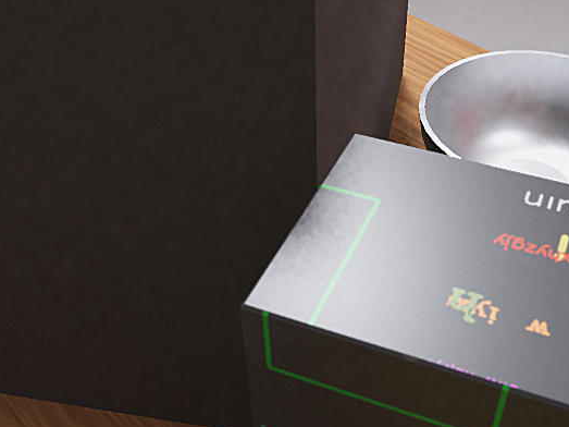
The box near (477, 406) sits 14.9 centimetres from the camera.
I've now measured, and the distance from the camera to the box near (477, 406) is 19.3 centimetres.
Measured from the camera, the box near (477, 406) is 19.3 centimetres away.
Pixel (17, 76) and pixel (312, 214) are 13.1 centimetres apart.
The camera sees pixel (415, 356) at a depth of 19.3 centimetres.
